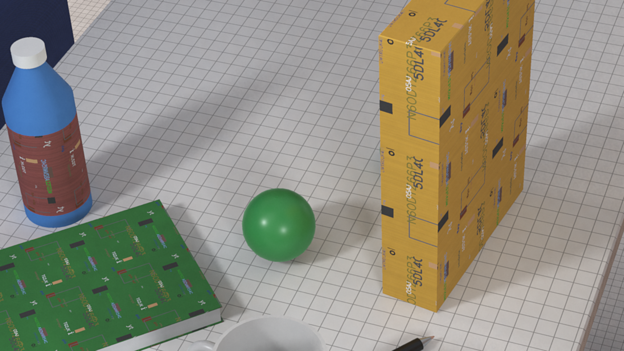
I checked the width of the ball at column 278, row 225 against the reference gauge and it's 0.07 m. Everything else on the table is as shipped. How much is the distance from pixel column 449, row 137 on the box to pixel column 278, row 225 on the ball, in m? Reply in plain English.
I get 0.21 m.
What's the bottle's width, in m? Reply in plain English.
0.07 m wide.
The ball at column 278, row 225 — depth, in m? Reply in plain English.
That's 1.43 m.
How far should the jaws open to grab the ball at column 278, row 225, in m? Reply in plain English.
Based on your figure, 0.07 m.
